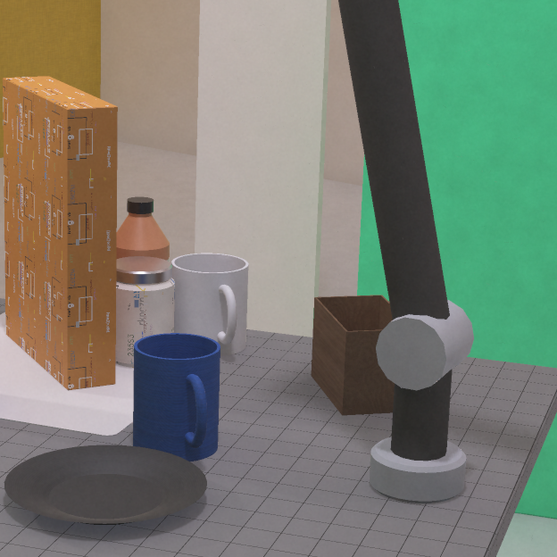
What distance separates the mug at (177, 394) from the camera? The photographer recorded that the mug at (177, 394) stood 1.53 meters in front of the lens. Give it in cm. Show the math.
Distance = 153.0 cm, as given
Answer: 153.0 cm
